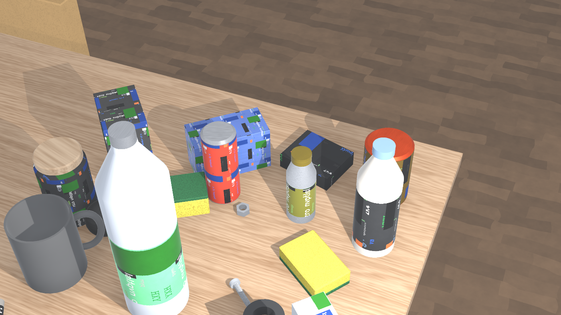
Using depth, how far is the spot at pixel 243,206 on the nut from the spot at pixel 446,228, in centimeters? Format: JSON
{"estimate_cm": 129.2}
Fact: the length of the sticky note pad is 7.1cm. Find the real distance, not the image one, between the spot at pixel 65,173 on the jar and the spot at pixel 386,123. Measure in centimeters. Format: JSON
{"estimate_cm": 176.3}
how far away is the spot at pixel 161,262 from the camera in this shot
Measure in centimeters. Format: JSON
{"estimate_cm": 90.5}
